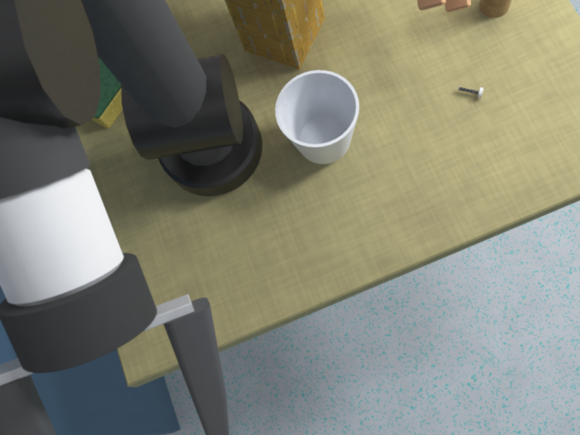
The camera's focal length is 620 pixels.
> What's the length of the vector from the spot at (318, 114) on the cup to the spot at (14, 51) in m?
0.449 meters
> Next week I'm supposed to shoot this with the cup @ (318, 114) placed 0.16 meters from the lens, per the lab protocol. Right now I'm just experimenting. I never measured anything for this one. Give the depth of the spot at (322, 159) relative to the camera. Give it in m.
0.663 meters
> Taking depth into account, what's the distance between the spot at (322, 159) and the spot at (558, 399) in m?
0.82 meters
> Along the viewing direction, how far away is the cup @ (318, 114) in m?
0.696 meters
